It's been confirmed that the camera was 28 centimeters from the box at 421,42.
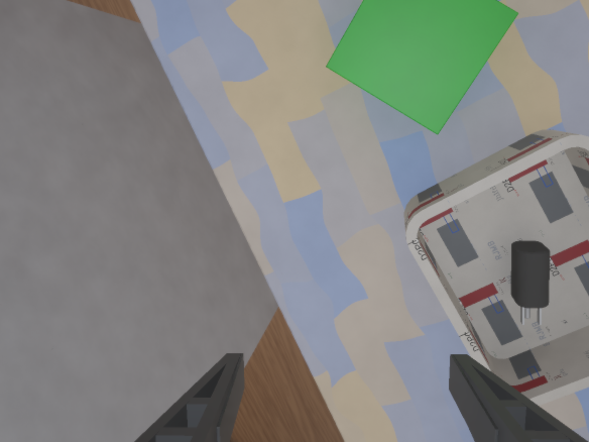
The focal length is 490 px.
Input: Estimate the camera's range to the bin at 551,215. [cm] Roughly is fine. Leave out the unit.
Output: 33
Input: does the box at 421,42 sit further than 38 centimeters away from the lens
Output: No.
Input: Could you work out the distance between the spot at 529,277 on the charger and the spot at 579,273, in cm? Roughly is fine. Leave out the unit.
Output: 5
